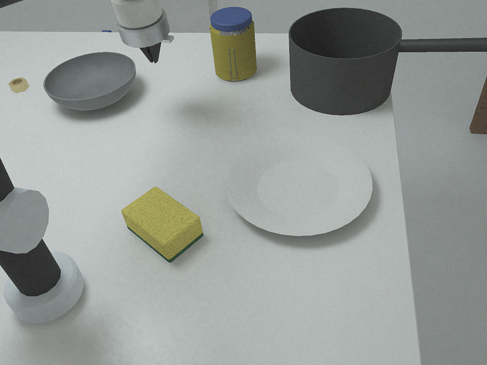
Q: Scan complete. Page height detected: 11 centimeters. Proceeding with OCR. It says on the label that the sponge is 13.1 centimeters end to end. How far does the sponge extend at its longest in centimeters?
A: 13.1 cm
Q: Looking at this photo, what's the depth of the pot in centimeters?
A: approximately 96.3 cm
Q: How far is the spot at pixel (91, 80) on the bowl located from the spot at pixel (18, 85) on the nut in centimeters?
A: approximately 18.7 cm
